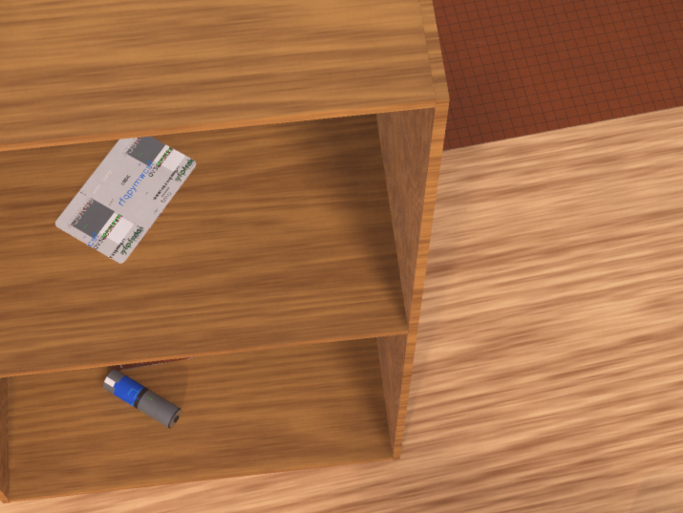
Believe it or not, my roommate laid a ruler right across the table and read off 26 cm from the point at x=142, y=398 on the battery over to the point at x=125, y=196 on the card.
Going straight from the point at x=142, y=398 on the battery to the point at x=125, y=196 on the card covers 26 cm.
